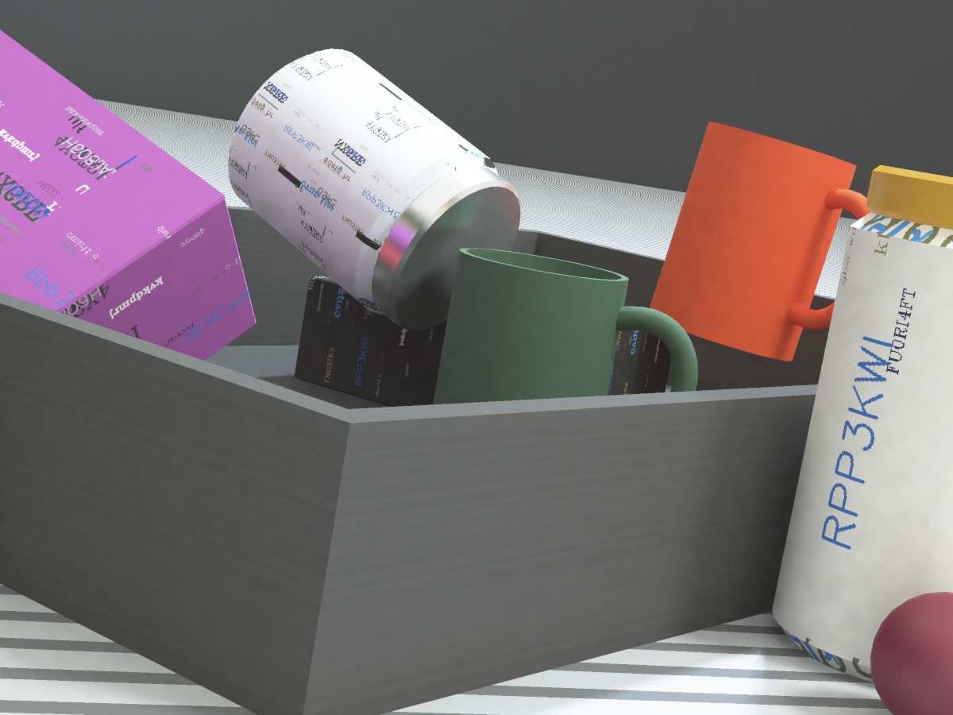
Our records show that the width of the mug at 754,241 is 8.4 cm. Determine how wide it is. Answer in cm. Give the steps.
Real span ≈ 8.4 cm (your figure)
Answer: 8.4 cm
